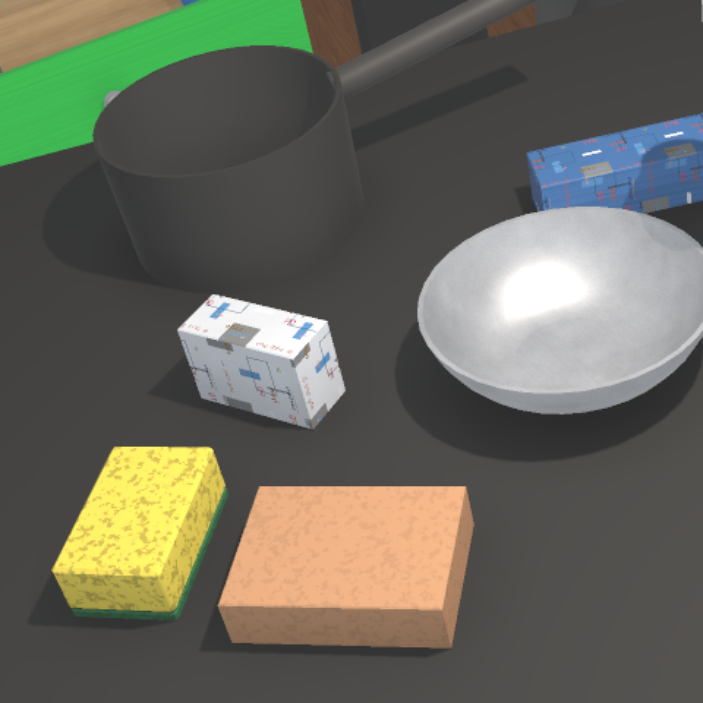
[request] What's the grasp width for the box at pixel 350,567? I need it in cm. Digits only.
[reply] 11.7
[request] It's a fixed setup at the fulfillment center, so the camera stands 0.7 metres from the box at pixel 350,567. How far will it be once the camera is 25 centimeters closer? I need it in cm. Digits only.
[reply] 45
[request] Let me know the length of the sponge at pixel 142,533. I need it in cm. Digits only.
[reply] 9.9
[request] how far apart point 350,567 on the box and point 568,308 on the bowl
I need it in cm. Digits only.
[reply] 25
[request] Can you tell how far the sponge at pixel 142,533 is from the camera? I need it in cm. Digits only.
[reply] 73.1
